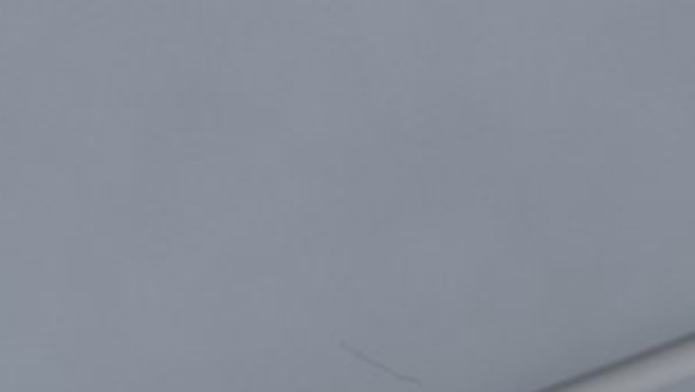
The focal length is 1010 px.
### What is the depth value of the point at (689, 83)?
0.142 metres

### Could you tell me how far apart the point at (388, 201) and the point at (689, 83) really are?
0.043 metres

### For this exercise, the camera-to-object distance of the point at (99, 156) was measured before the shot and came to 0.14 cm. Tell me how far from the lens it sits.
Roughly 0.137 metres. The 0.14 cm figure must have the wrong number or unit.

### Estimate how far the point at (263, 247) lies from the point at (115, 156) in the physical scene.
0.025 metres

